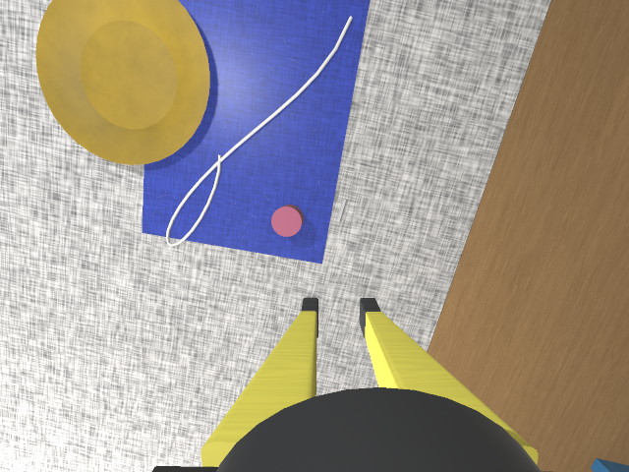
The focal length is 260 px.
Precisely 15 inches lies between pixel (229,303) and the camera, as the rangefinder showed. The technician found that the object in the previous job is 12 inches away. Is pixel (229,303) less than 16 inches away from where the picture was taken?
yep

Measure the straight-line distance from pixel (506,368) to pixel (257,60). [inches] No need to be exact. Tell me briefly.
I get 59 inches.

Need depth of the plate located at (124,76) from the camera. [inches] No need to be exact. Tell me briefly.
13 inches.

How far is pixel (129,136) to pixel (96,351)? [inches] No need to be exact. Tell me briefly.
I get 13 inches.

